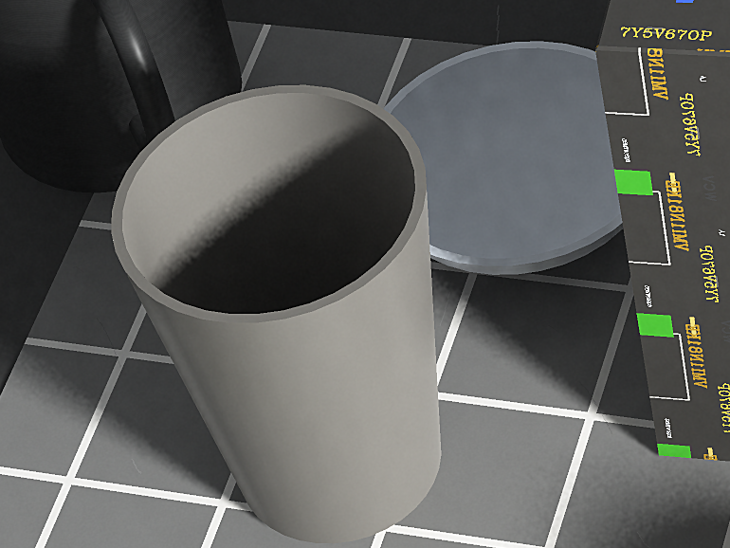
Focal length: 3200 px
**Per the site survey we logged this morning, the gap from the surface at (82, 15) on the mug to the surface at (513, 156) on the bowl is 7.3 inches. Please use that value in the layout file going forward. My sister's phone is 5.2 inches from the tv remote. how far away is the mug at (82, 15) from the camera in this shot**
49.6 inches

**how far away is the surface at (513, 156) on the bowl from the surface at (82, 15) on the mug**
7.3 inches

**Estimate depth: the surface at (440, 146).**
51.4 inches

